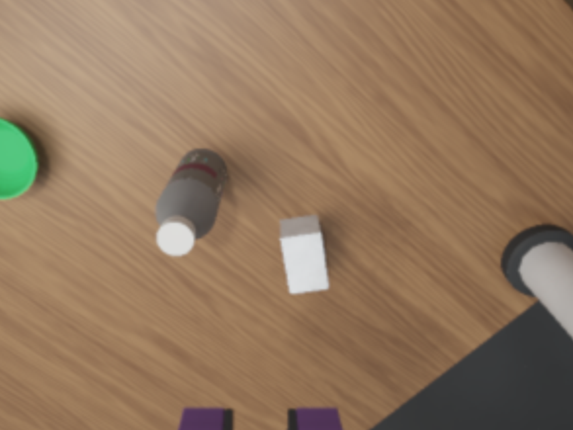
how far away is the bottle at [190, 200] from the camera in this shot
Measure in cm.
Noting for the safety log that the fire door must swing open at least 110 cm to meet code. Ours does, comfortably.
42
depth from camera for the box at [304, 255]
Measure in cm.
54.1
